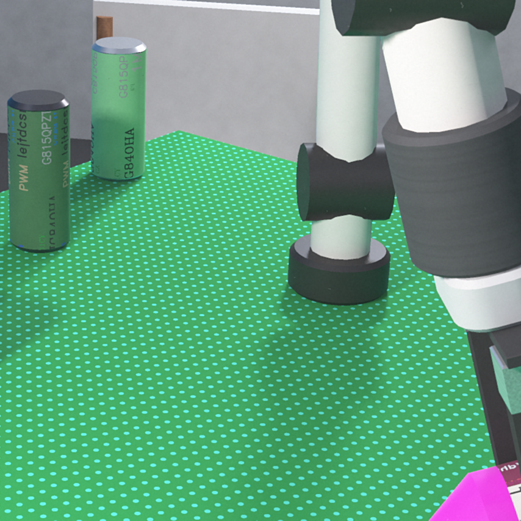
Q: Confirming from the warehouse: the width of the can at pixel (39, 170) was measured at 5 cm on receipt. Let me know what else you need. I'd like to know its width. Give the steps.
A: Actual span: about 5.0 cm, as given
There's nothing to calculate: the width is 5.0 cm.
